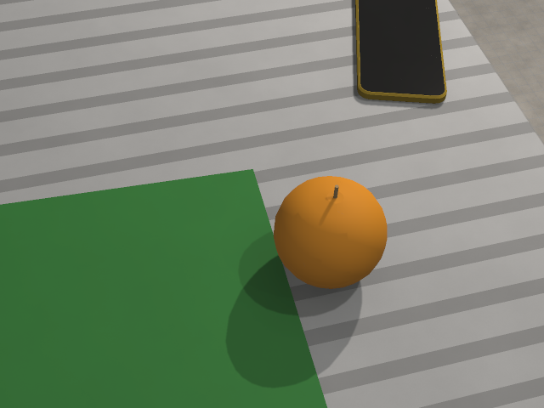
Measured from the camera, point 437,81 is 81.8 cm away.
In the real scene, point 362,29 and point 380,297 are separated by 27.4 cm, point to point.
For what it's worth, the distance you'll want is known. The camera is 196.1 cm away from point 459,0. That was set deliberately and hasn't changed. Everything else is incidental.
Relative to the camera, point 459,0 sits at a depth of 196.1 cm.
